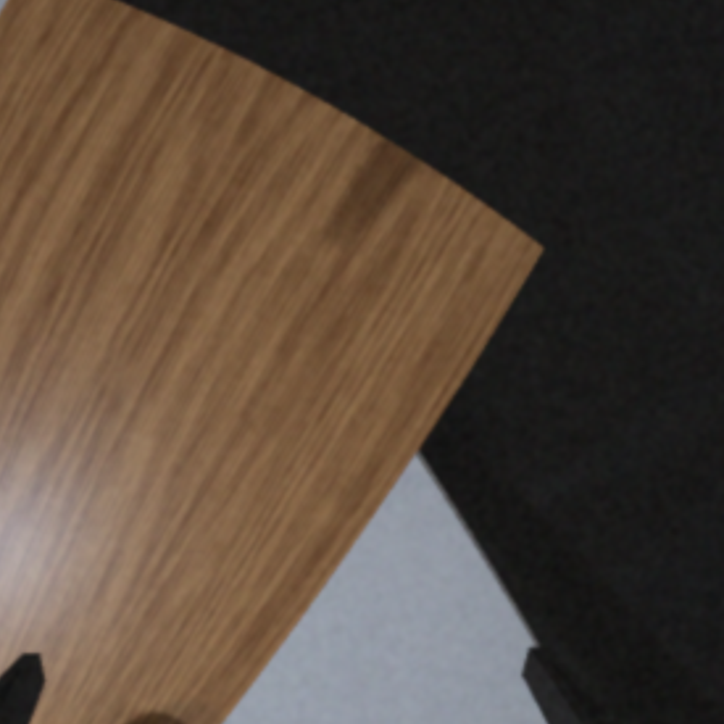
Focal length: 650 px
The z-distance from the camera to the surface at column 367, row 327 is 0.255 metres.
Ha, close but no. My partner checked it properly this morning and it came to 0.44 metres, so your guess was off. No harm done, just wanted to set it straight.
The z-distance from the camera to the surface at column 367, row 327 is 0.44 metres.
